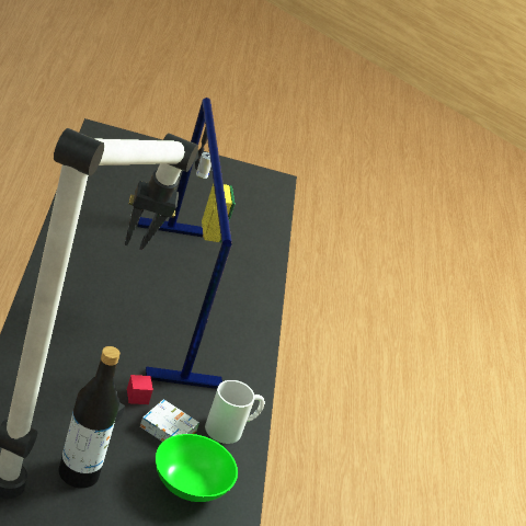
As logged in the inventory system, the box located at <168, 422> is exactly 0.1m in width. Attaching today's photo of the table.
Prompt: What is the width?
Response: 0.1m

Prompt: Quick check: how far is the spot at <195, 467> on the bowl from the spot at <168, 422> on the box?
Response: 0.13m

